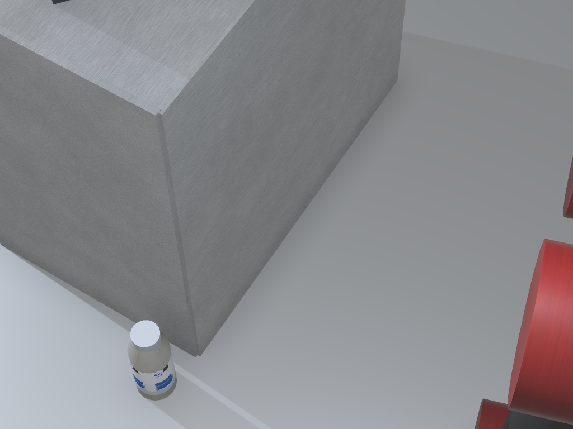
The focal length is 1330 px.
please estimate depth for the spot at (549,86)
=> Maybe 1637 millimetres.
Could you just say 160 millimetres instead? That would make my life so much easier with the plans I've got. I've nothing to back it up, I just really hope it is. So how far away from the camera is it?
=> Roughly 1637 millimetres from the viewpoint.
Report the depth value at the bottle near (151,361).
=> Somewhere near 1354 millimetres.
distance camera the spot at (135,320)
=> The spot at (135,320) sits about 1475 millimetres away.
